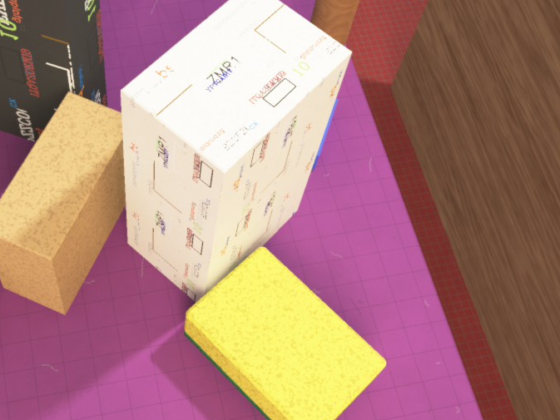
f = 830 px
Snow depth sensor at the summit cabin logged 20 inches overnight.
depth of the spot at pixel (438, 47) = 47 inches.
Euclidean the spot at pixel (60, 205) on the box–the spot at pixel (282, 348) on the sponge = 5 inches.
